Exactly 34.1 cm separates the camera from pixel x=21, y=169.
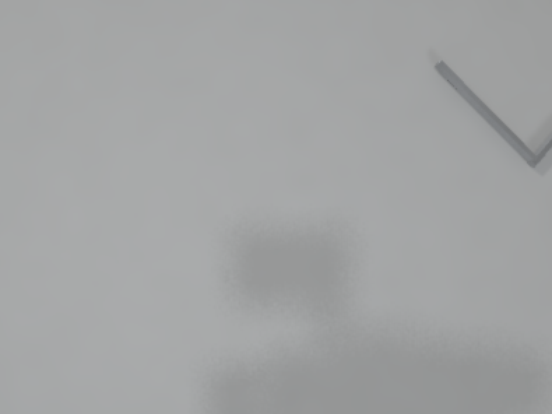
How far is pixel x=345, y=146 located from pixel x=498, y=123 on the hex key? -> About 9.9 cm
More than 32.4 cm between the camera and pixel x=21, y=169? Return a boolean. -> True
